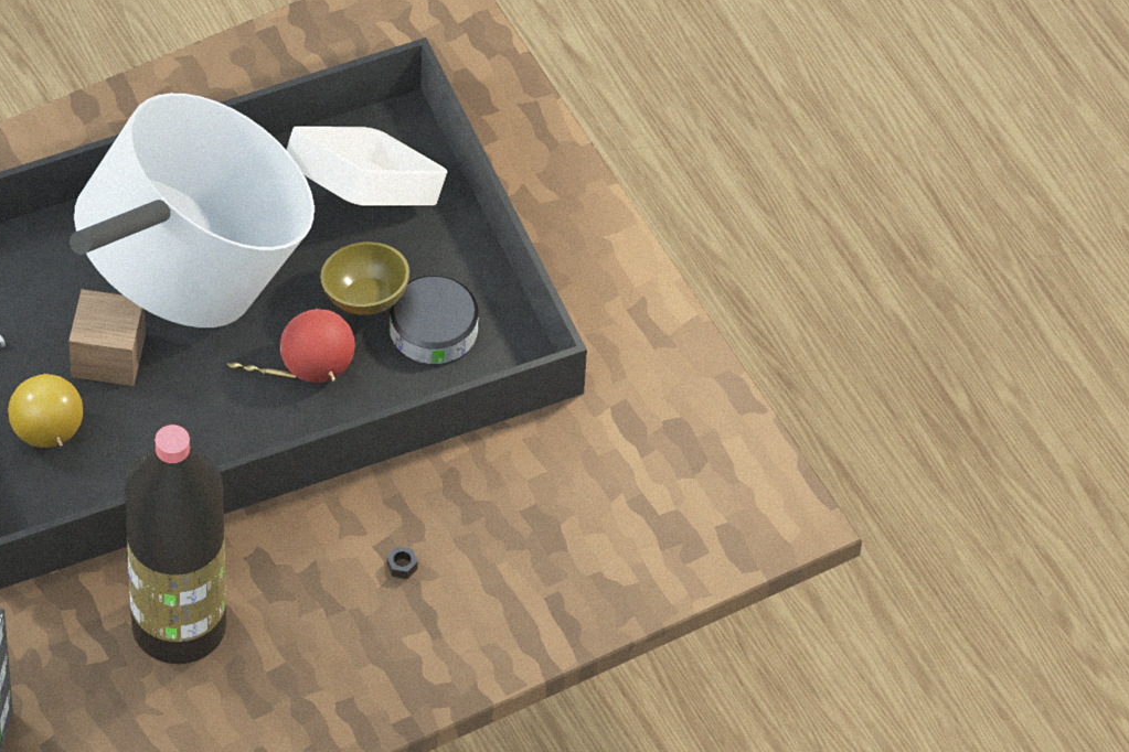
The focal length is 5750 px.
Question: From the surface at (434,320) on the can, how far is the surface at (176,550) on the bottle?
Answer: 1.5 ft

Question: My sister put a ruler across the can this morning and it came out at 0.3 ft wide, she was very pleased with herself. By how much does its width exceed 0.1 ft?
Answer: 0.2 ft

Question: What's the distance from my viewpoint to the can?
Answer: 19.8 ft

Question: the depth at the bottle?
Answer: 18.6 ft

